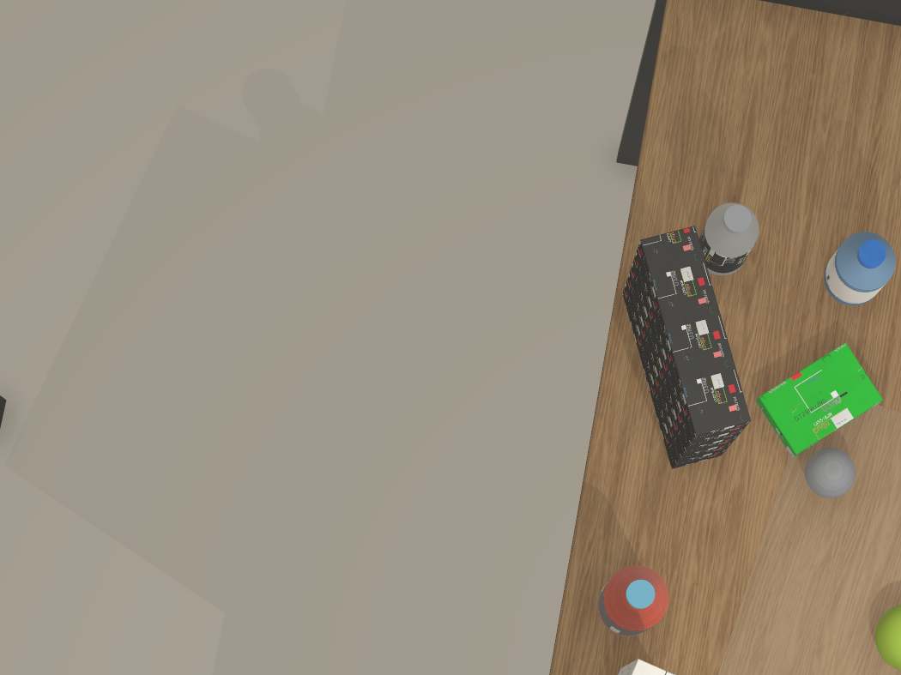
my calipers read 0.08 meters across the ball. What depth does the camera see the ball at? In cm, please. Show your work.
Real size = 8.0 cm (your figure)
Edge pixels: (812, 455), (847, 490)
Size in pixels = √((847 − 812)² + (490 − 455)²) = 49 px
Focal length ≈ 2430 px
Depth = focal length × real size / size in pixels = 2430 × 8.0 / 49 = 396.7 cm
